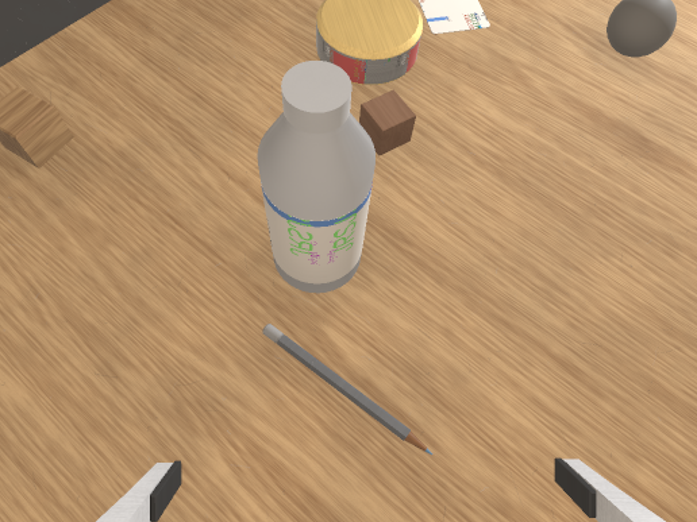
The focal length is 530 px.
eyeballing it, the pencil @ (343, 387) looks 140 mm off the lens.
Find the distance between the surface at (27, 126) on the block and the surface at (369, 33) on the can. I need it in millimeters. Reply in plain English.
A straight line from the surface at (27, 126) on the block to the surface at (369, 33) on the can would be 253 mm long.
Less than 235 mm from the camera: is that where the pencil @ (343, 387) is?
Nope.
